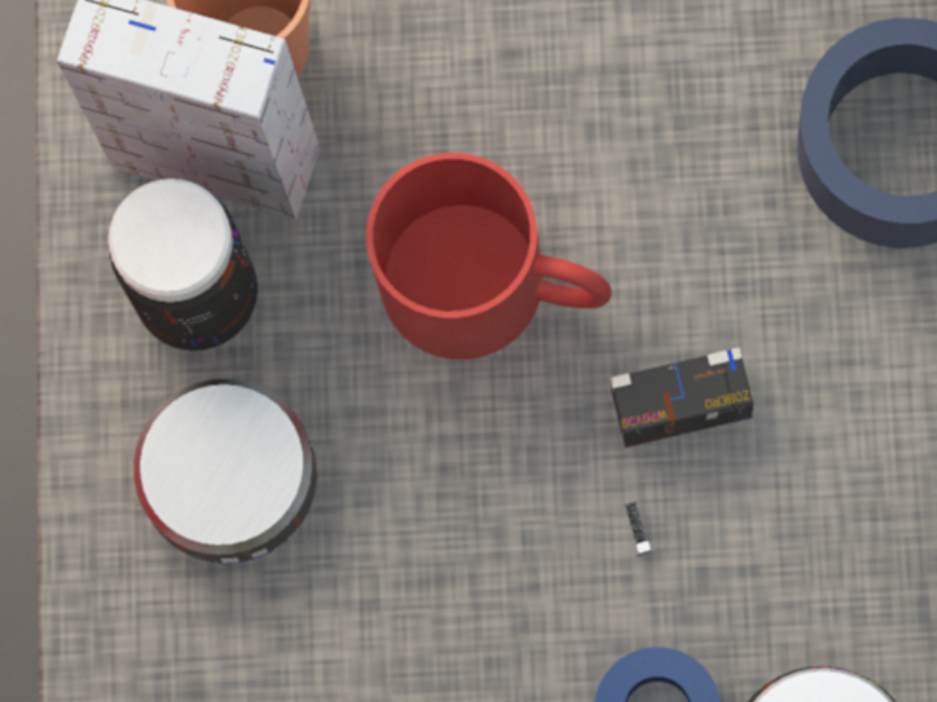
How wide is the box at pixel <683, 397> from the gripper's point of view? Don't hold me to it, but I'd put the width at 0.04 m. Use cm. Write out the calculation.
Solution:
Distance ≈ 182.6 cm
Endpoints: (674, 362), (690, 431)
Apparent size = √((690 − 674)² + (431 − 362)²) = 71 px
Focal length ≈ 3830 px
Physical size = distance × apparent size / focal length = 182.6 × 71 / 3830 = 3.4 cm
